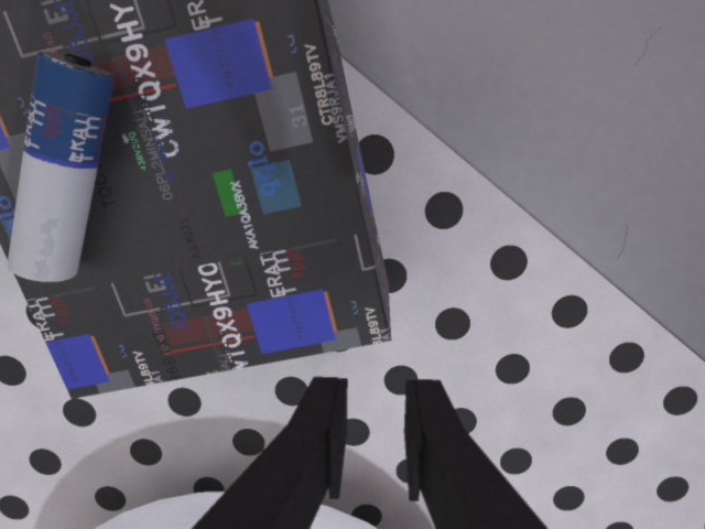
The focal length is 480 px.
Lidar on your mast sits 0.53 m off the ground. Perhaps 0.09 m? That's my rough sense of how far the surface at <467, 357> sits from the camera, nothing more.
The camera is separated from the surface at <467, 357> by 0.18 m.
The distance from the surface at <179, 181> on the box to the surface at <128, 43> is 0.03 m.
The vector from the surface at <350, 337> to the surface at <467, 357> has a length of 0.07 m.
